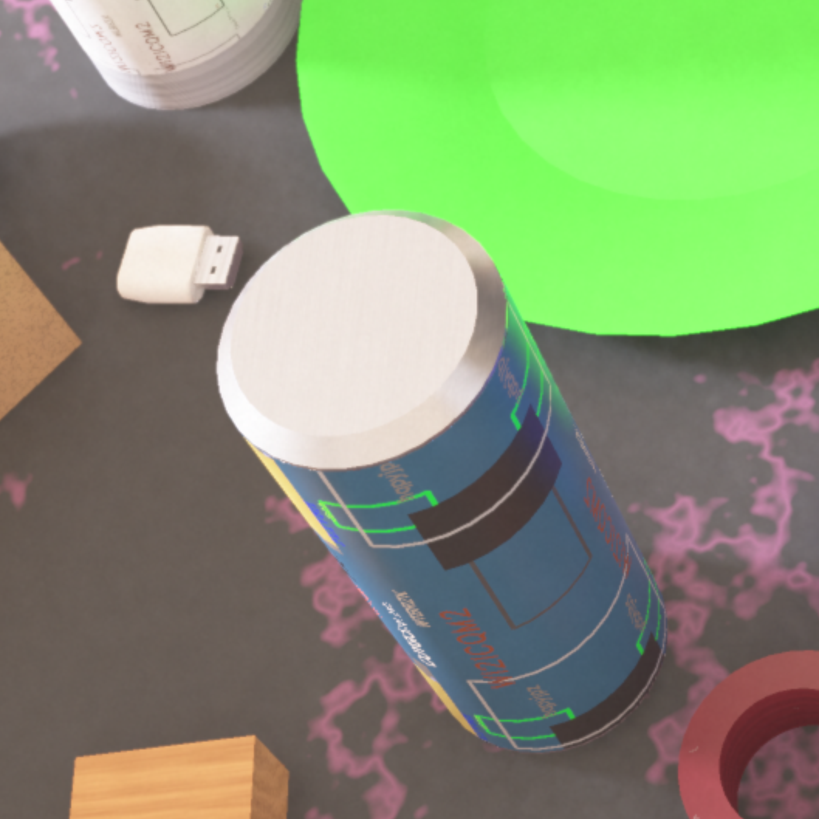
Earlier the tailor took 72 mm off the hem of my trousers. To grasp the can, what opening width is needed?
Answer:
~51 mm
